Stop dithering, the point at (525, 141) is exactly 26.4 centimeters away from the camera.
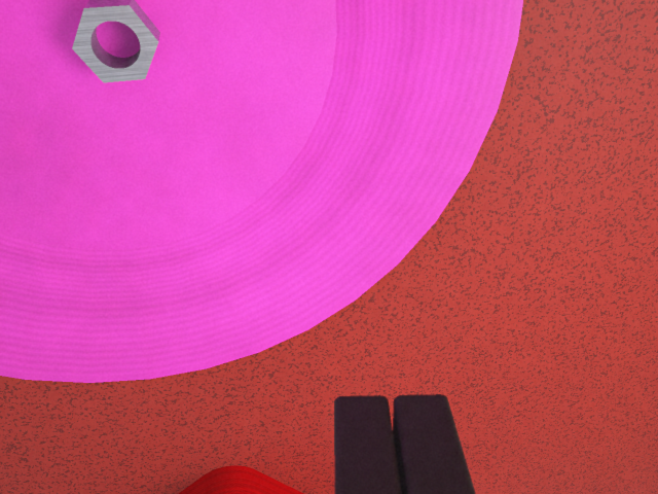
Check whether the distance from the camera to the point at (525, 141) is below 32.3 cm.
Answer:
Yes
